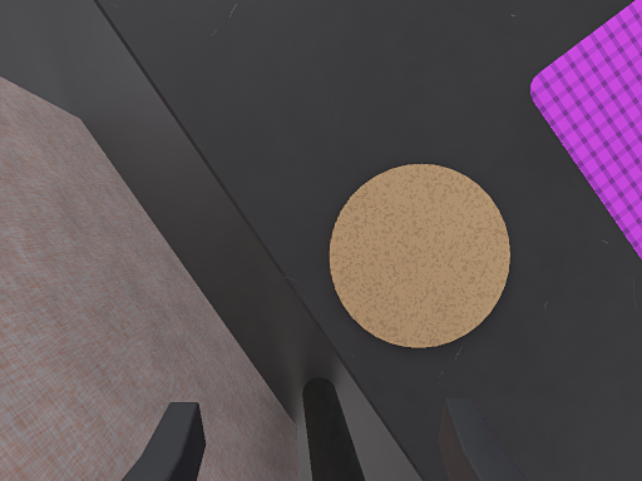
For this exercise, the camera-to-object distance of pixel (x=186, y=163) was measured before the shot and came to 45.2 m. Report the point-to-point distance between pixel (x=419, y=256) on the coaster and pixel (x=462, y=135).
2.8 in
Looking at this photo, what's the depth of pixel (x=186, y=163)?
I think there's been a mix-up: it looks like 45.2 in, not 45.2 m.
